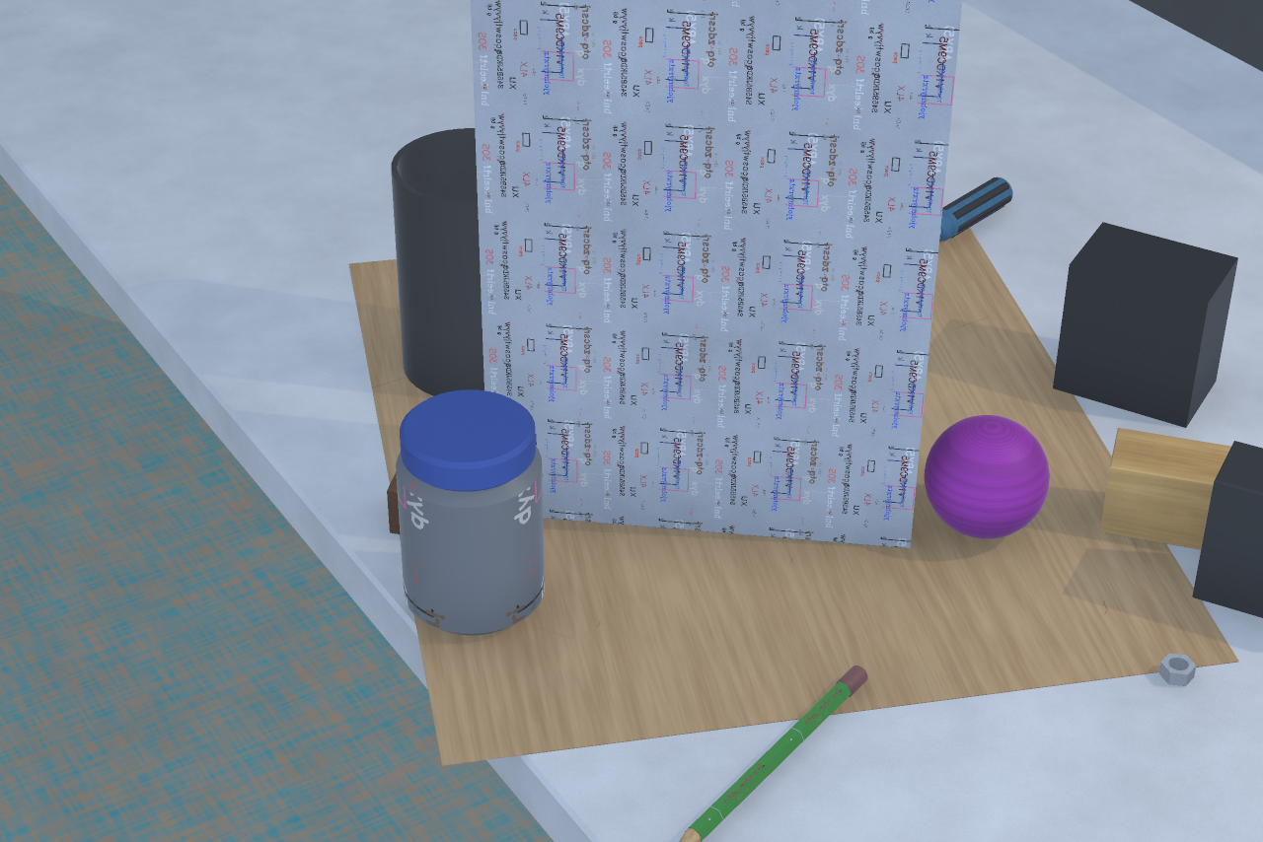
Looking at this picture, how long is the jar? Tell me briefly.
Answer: 105 millimetres, roughly.
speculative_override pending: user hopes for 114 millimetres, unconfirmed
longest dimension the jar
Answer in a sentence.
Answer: My estimate is 105 millimetres.
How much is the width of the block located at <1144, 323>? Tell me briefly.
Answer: Around 82 millimetres, I'd say.
